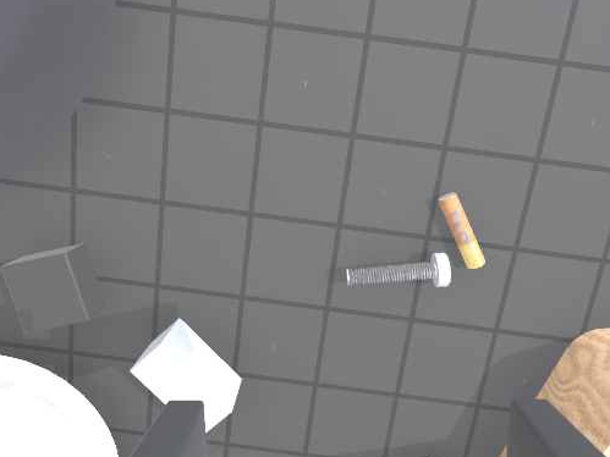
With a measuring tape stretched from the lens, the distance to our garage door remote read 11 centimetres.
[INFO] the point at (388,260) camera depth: 27 centimetres
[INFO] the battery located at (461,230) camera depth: 25 centimetres
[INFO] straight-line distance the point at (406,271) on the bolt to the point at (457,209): 4 centimetres
